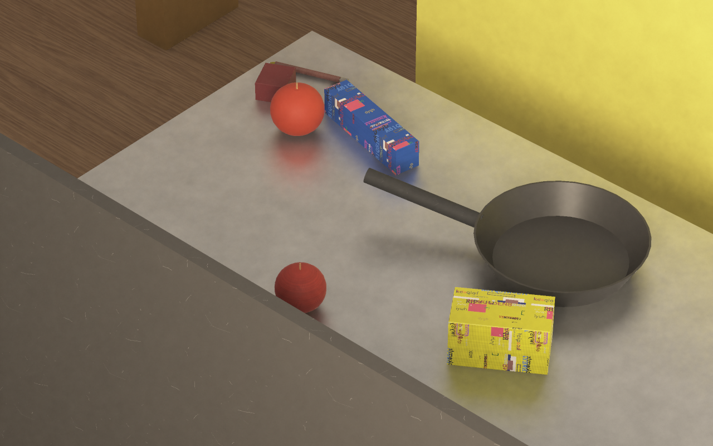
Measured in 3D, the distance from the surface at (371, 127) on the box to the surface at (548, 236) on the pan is 0.32 m.
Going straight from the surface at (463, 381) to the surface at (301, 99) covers 0.57 m.
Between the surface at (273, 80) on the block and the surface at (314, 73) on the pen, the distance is 0.08 m.
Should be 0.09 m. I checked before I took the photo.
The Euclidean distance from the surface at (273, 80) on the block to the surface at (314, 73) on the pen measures 0.09 m.
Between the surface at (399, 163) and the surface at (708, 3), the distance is 0.56 m.
